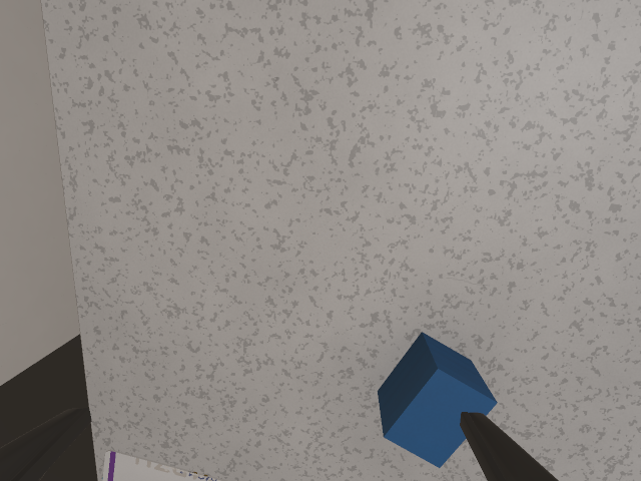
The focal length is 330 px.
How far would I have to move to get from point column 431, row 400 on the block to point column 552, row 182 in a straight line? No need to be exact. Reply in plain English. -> Point column 431, row 400 on the block and point column 552, row 182 are 0.09 m apart.
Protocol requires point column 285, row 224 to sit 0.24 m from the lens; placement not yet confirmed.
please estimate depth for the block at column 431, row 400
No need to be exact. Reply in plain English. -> The distance from the camera to the block at column 431, row 400 is 0.12 m.
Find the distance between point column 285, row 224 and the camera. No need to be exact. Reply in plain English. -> Along the camera's viewing axis, point column 285, row 224 is 0.13 m out.
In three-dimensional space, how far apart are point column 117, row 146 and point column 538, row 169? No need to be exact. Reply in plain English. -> The direct distance between point column 117, row 146 and point column 538, row 169 works out to 0.16 m.
